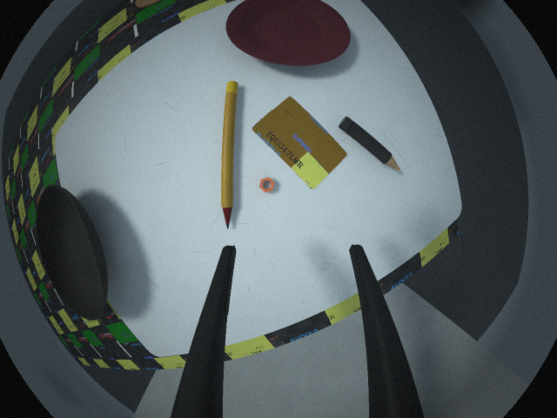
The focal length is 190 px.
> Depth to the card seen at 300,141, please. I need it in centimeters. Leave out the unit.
17.8
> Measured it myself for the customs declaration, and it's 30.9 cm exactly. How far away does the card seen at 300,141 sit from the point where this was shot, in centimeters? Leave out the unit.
30.9
